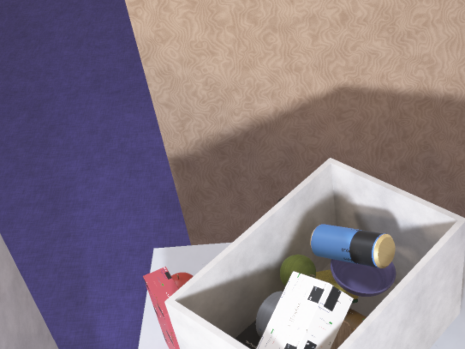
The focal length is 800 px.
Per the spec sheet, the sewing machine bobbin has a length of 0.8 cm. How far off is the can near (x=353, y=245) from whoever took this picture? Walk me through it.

Physical size ≈ 13.9 cm
Edges: (310, 239), (394, 252)
Size in pixels = √((394 - 310)² + (252 - 239)²) = 85 px
Distance from the camera = focal length × physical size / size in pixels = 800 × 13.9 / 85 = 130.8 cm
